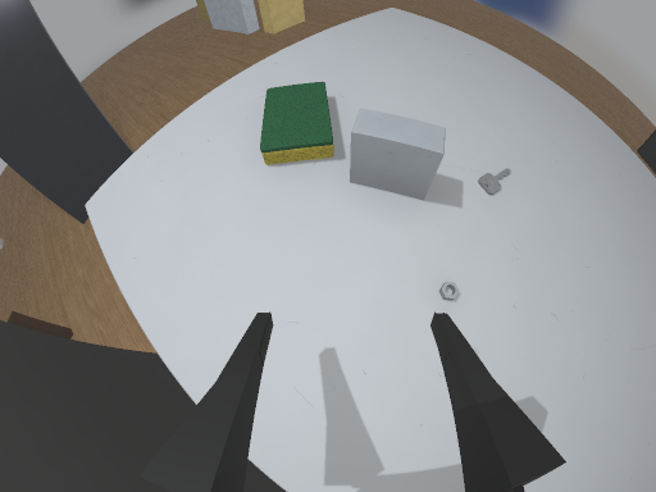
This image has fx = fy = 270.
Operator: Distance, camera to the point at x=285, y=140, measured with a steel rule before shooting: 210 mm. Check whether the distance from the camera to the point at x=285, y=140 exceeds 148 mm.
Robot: yes
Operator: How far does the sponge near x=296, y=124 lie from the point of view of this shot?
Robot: 217 mm
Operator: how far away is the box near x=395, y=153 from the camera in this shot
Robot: 169 mm
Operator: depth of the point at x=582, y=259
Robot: 177 mm
